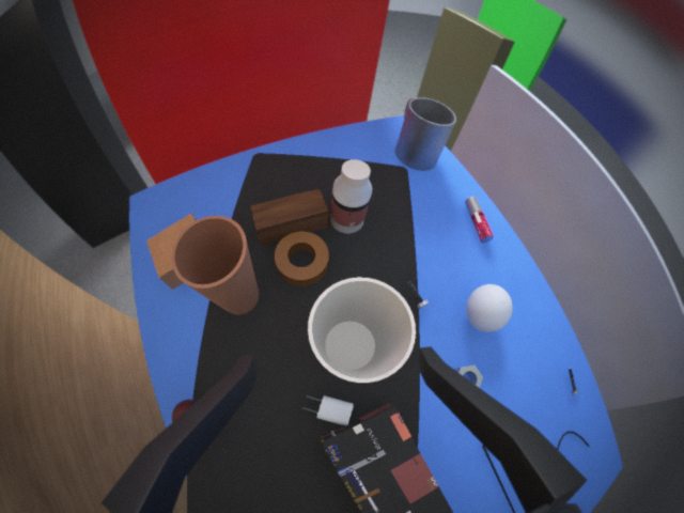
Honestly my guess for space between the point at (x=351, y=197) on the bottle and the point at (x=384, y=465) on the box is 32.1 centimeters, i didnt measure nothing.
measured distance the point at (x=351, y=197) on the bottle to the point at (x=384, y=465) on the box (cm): 27.4
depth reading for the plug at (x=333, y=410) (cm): 24.5
